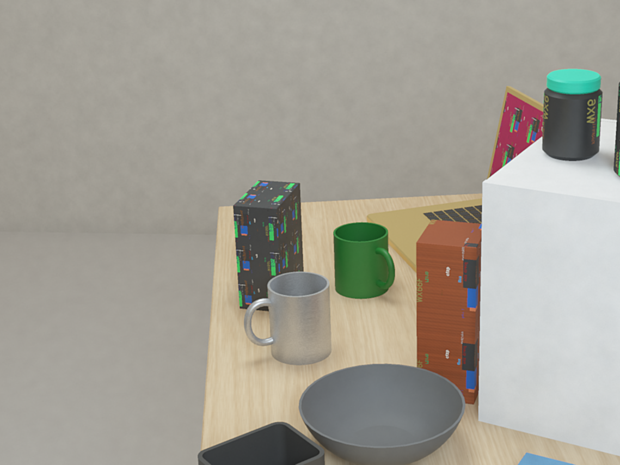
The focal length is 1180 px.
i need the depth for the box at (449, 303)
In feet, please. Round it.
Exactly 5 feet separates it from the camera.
5 feet
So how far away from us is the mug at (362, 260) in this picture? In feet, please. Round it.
6 feet
